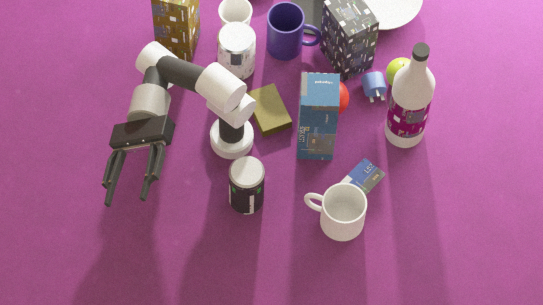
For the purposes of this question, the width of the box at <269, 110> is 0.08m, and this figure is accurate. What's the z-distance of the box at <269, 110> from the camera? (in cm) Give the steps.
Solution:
Real size = 8.0 cm, as given
Opposite edges: (253, 116), (283, 103)
Size in pixels = √((283 − 253)² + (116 − 103)²) = 33 px
Focal length ≈ 1440 px
Distance = focal length × real size ÷ size in pixels = 1440 × 8.0 ÷ 33 = 349.1 cm
